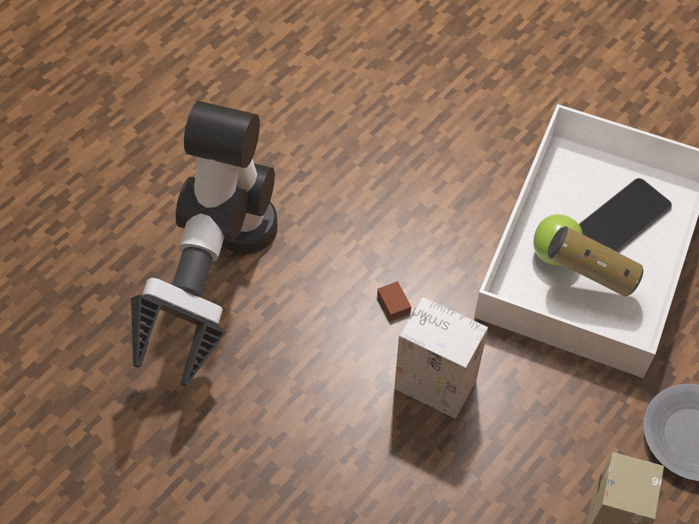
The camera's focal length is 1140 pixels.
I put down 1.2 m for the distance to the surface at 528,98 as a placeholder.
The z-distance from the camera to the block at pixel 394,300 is 1.7 m.
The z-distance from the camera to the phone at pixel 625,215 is 1.79 m.
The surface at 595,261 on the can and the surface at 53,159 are 0.88 m apart.
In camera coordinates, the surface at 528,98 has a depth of 1.94 m.
